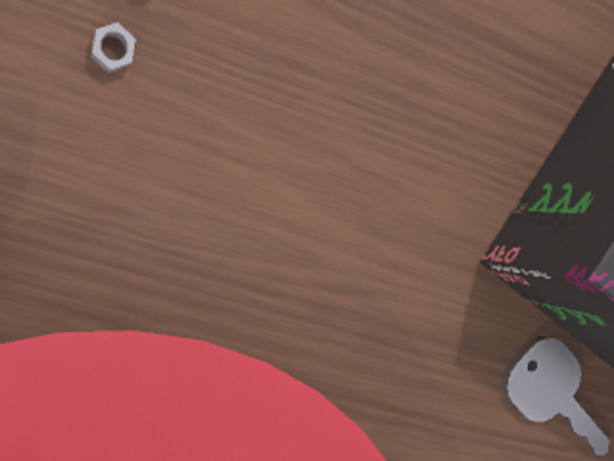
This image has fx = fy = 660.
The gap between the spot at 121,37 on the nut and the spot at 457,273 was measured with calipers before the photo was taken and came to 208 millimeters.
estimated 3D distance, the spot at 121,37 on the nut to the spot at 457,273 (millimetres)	208
